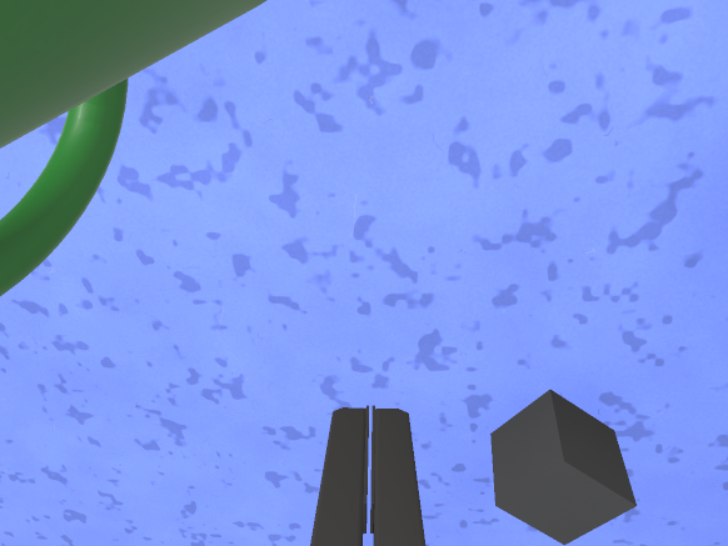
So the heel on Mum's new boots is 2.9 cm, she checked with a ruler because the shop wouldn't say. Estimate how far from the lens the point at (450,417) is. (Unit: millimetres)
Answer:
184 mm.
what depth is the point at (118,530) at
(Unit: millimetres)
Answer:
249 mm.
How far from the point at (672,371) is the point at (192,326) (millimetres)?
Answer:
143 mm.
